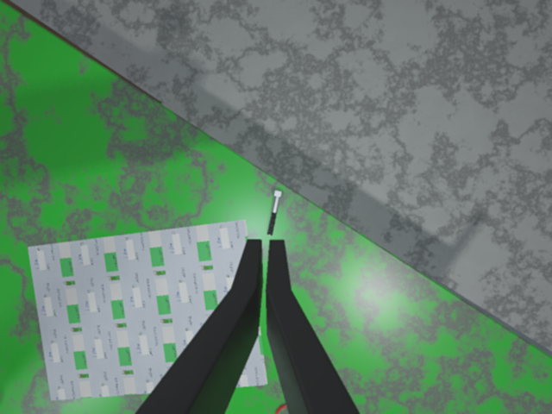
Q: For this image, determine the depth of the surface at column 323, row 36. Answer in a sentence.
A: The scene depth at the surface at column 323, row 36 is 114.8cm.
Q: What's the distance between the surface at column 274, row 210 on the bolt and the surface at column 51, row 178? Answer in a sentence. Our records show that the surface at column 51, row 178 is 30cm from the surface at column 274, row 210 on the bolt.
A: Measured in 3D, the distance from the surface at column 274, row 210 on the bolt to the surface at column 51, row 178 is 30cm.
